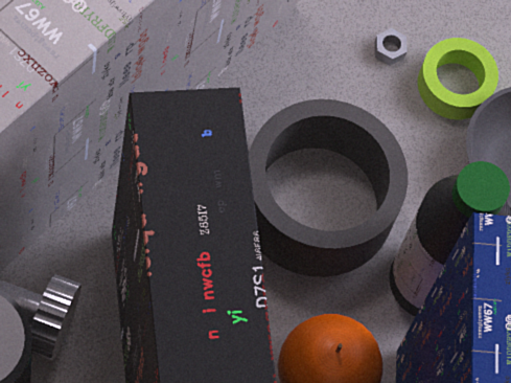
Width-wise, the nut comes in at 0.02 m.
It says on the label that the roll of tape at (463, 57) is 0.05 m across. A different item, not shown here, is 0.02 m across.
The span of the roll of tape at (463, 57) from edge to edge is 0.05 m.
